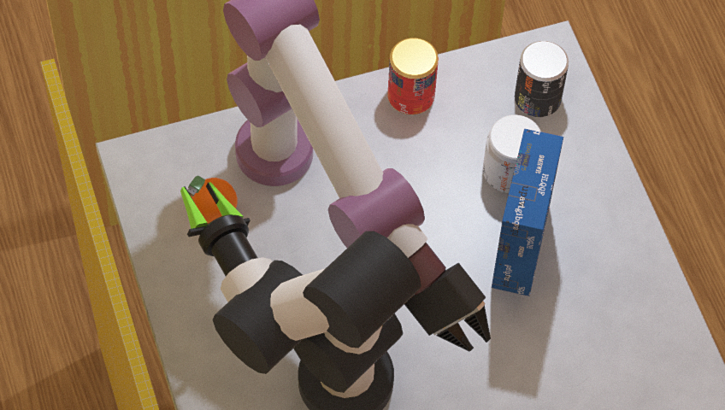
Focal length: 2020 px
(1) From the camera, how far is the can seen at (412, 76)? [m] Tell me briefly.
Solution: About 3.04 m from the camera.
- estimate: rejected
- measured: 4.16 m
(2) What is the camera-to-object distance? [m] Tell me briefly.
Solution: According to the information above, 4.16 m.
